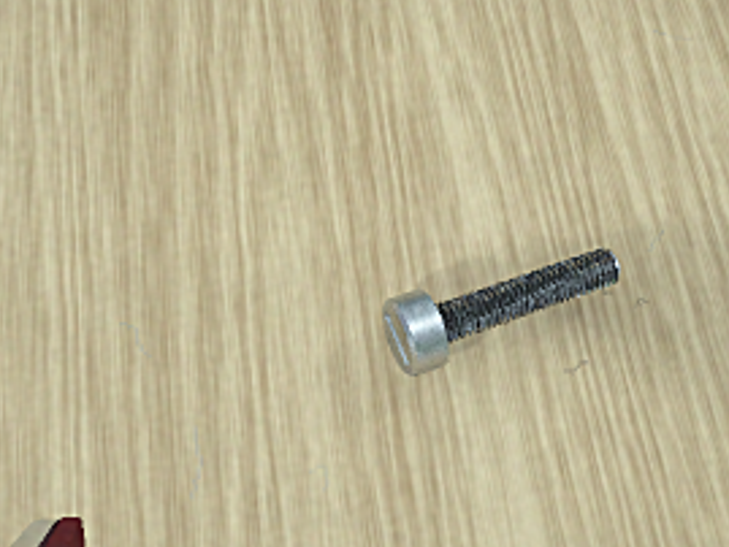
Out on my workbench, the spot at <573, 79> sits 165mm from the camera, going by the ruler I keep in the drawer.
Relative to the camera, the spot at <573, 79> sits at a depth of 165mm.
